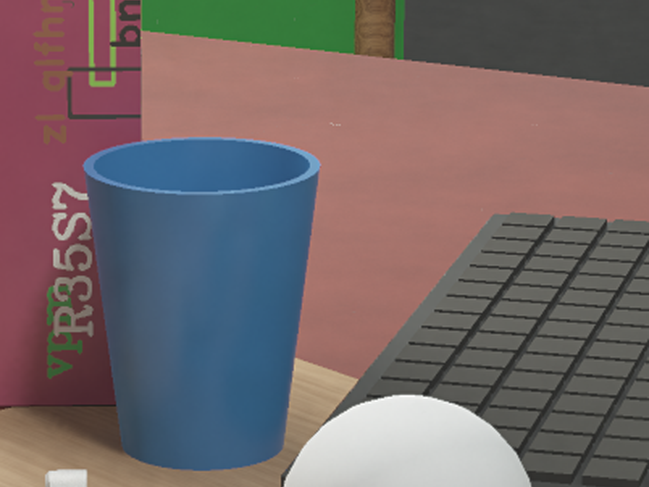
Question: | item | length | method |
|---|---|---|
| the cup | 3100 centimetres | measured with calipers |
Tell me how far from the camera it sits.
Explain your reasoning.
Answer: 3100 centimetres can't be right, so I'll go by the picture.
Actual span ≈ 10.6 cm
Edges: (201, 137), (201, 470)
Span in pixels = 470 - 137 = 333 px
Focal length ≈ 3470 px
Depth = focal length × actual span / span in pixels = 3470 × 10.6 / 333 = 110.5 cm
